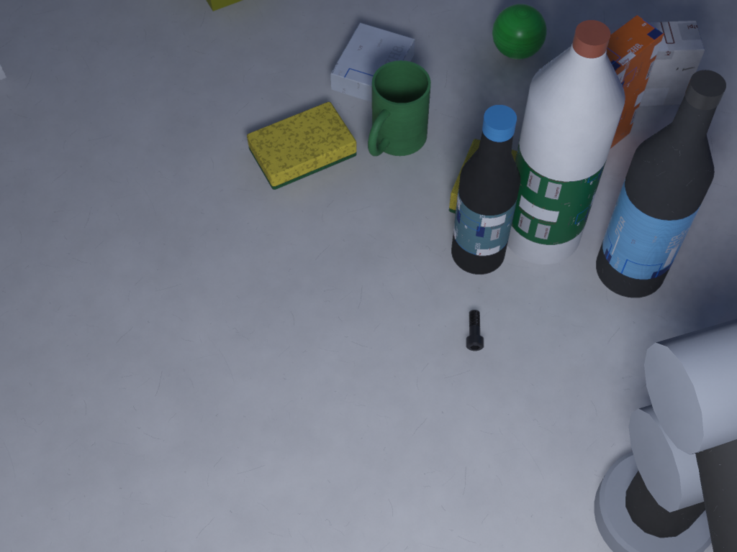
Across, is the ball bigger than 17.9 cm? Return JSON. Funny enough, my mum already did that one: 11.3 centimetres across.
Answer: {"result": false}
